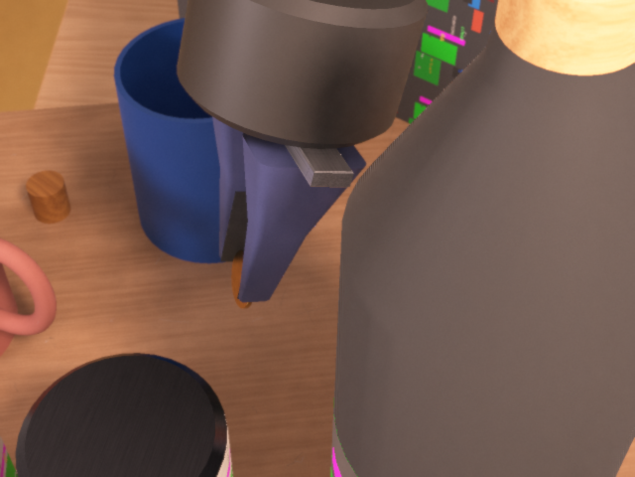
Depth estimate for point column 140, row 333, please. 50.9 cm.
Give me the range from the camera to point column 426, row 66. 58 cm.
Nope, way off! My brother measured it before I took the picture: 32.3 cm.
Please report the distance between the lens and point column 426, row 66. 32.3 cm.
